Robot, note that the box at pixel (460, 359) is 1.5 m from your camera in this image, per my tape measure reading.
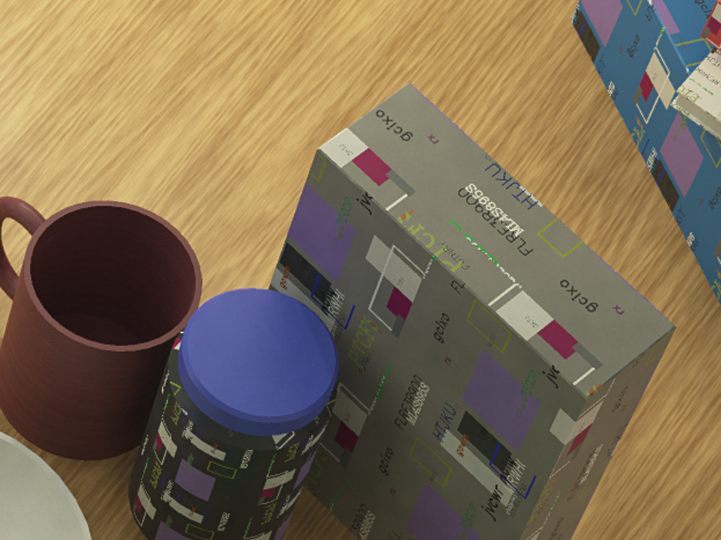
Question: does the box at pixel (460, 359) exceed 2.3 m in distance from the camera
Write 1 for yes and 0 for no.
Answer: 0

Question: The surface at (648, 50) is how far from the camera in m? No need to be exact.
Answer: 1.7 m

